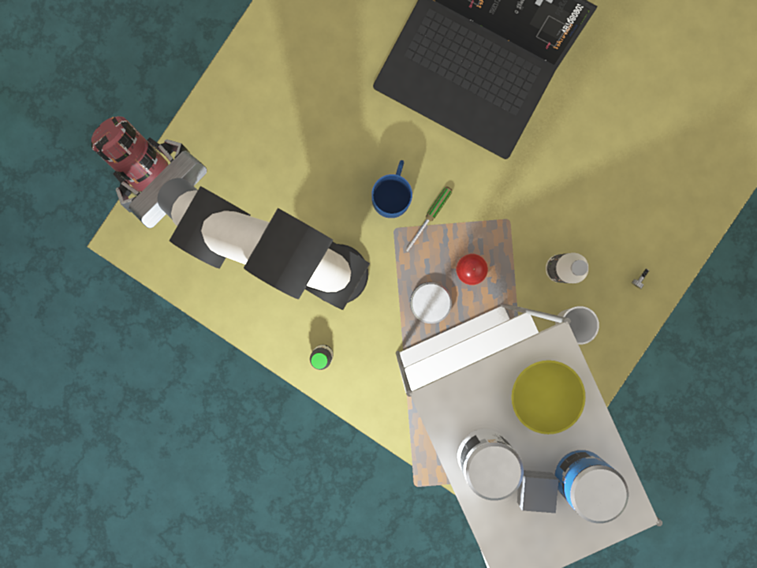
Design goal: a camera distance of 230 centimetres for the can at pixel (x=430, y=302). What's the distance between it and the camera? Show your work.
Physical size ≈ 8.4 cm
Edge pixels: (410, 302), (451, 302)
Apparent size = 451 − 410 = 41 px
Focal length ≈ 910 px
Distance from the camera = focal length × physical size ÷ apparent size = 910 × 8.4 ÷ 41 = 186.4 cm
